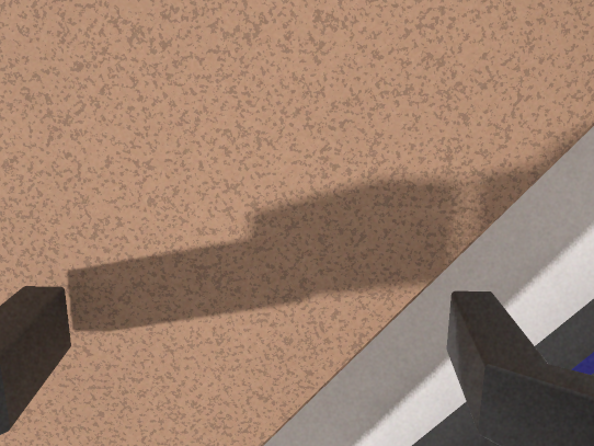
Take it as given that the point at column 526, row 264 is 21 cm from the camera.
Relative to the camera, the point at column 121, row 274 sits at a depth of 16 cm.
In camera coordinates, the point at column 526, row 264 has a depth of 21 cm.
